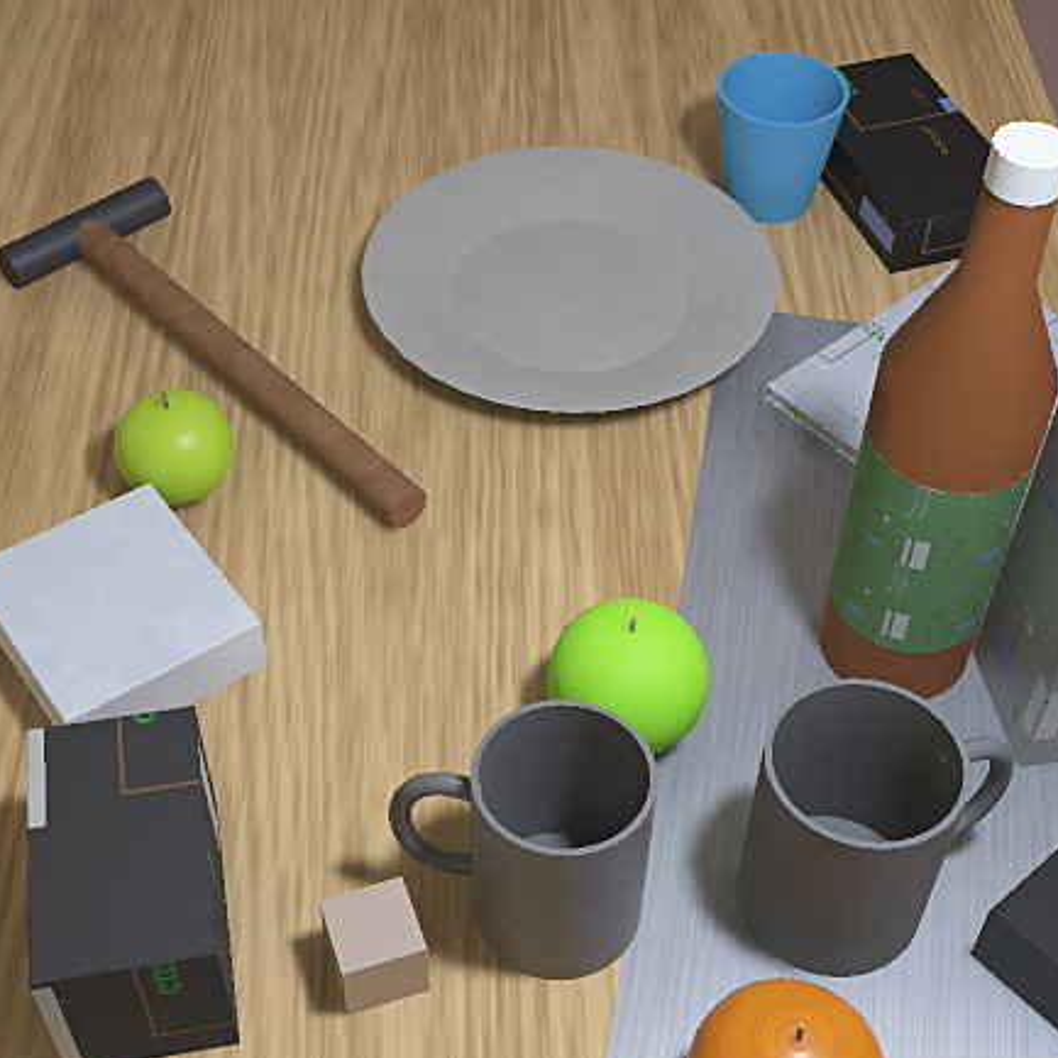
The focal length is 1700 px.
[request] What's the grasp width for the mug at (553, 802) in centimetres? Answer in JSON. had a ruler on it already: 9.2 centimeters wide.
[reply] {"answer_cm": 9.2}
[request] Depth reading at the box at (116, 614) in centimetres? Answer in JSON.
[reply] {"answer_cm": 74.5}
